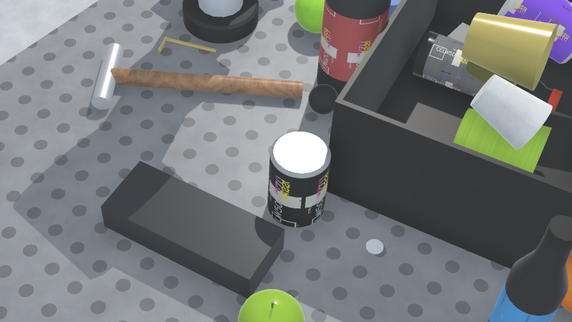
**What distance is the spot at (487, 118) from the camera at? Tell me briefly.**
Approximately 43.2 inches.

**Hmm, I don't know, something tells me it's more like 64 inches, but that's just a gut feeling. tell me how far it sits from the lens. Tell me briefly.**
Somewhere near 43.2 inches.

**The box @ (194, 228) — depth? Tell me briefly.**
42.2 inches, roughly.

